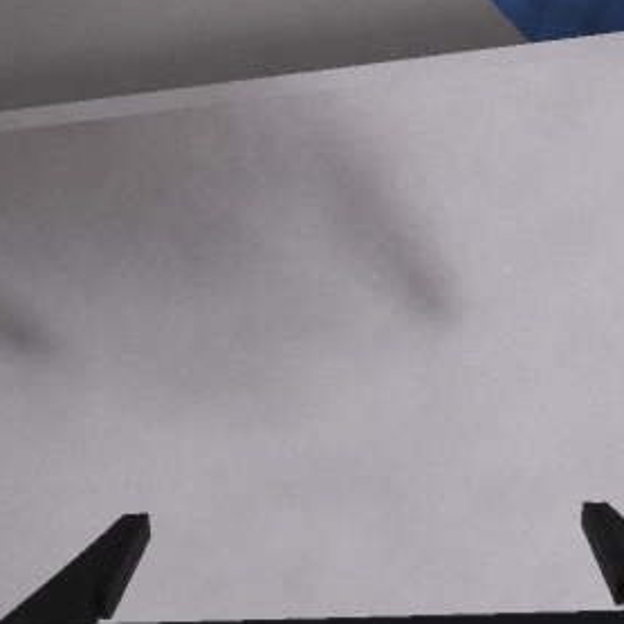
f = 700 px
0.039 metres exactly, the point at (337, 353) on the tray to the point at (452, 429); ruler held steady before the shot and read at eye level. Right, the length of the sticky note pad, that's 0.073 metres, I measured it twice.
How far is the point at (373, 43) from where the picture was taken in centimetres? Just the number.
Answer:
16.7
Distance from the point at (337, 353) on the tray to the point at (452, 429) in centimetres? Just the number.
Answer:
3.9
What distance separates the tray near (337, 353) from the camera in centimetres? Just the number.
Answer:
19.1
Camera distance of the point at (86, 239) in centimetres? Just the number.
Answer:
18.3
